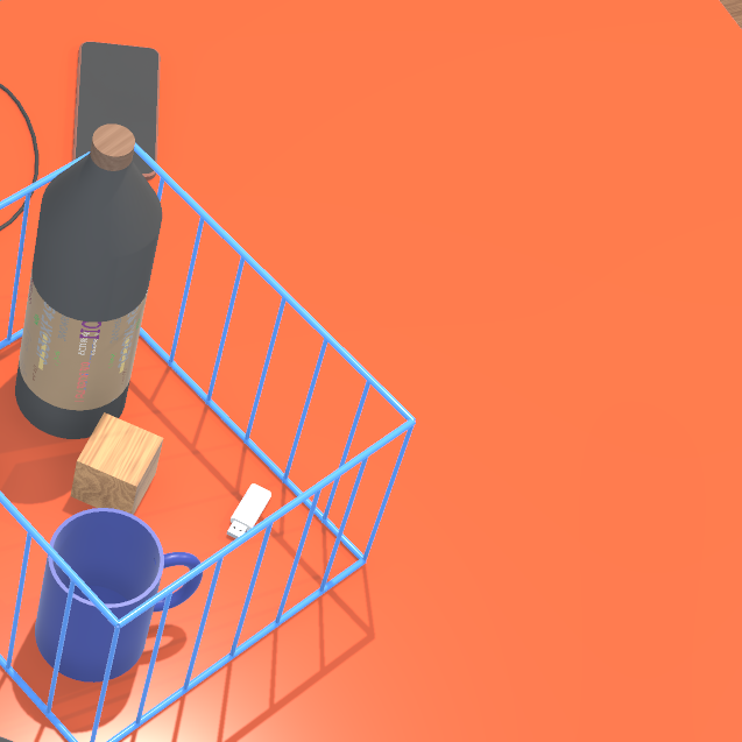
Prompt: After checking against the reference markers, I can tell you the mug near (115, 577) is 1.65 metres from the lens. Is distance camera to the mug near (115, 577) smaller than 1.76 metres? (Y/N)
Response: Y

